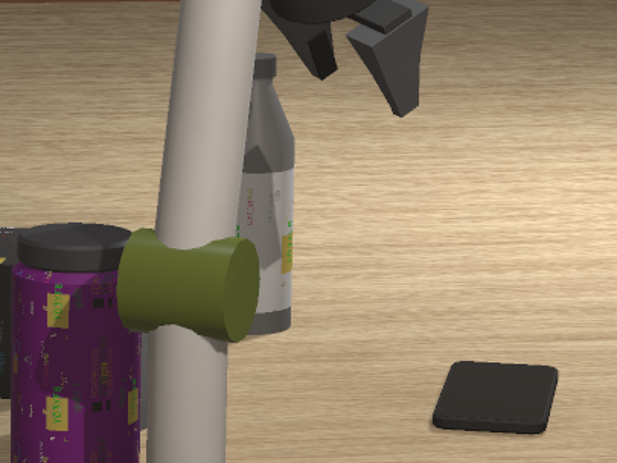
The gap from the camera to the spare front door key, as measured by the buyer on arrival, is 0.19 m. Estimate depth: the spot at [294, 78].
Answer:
The depth is 3.24 m.
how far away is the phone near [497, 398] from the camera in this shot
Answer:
About 2.03 m from the camera.
